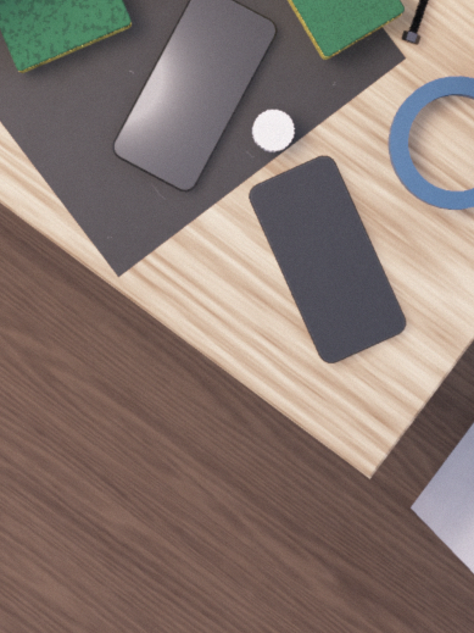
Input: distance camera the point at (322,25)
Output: about 2.24 meters
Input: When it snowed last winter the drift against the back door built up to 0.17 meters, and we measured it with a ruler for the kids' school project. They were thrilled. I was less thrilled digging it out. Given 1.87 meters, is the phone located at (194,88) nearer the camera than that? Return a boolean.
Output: false
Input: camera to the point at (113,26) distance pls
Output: about 2.24 meters
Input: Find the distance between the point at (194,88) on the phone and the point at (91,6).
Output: about 0.1 meters
